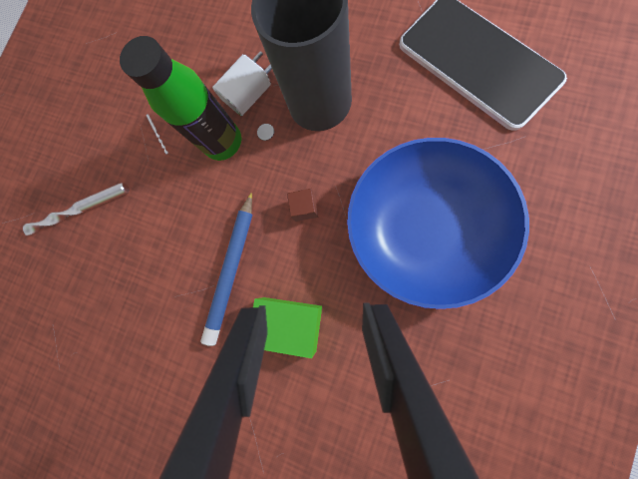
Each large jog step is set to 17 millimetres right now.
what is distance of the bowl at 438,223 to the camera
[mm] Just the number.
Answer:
276
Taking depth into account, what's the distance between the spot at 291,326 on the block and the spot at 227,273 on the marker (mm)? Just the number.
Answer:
80
